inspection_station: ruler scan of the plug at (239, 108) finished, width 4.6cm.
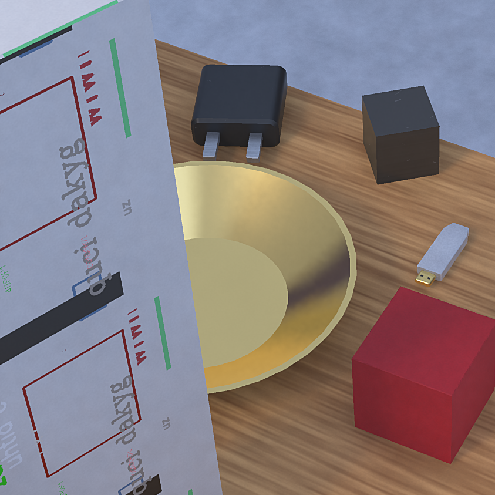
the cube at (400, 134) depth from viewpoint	79.1cm
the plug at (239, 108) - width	4.6cm
